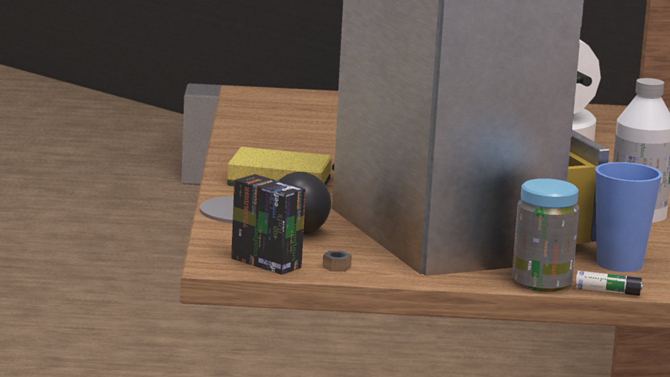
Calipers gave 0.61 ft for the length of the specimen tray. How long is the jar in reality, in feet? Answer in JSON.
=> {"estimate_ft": 0.4}
